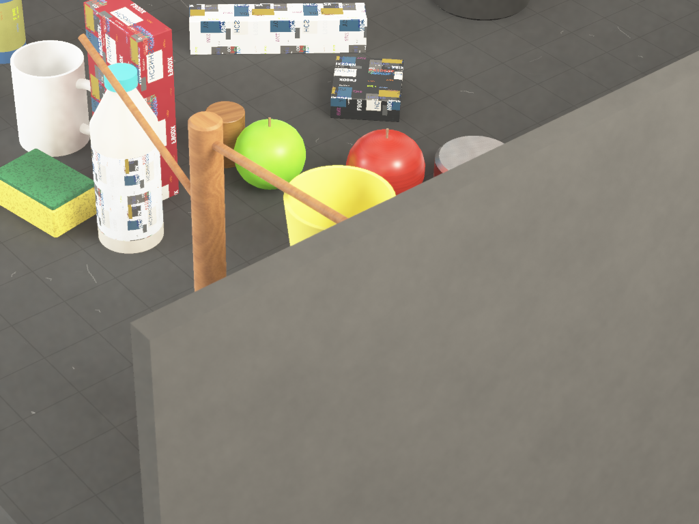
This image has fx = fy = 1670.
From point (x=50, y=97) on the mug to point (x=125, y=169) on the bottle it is 7.3 in.
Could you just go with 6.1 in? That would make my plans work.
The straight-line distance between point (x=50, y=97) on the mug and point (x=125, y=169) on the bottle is 7.3 in.
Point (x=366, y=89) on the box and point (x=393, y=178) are 7.8 in apart.
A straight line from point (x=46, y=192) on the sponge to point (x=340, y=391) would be 23.1 in long.
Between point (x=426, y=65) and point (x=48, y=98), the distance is 17.4 in.
